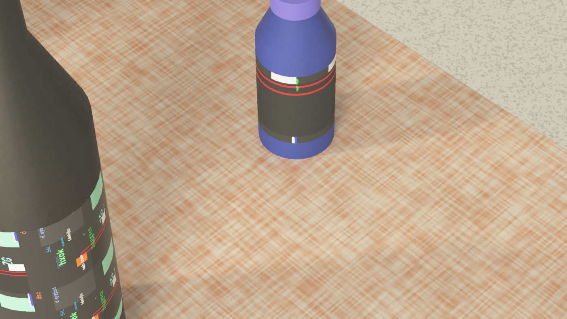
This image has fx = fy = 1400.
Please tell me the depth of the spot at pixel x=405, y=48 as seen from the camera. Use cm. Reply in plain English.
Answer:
Close to 95.6 cm.
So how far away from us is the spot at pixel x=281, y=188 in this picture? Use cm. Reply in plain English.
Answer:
The spot at pixel x=281, y=188 sits about 87.2 cm away.
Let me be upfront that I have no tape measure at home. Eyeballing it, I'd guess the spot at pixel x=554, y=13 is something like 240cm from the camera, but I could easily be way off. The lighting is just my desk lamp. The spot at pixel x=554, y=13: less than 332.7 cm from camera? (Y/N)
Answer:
Y
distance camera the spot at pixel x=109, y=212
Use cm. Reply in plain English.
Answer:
The camera is 86 cm from the spot at pixel x=109, y=212.
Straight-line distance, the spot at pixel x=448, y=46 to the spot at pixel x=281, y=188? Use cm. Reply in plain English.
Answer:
Just about 141 cm.
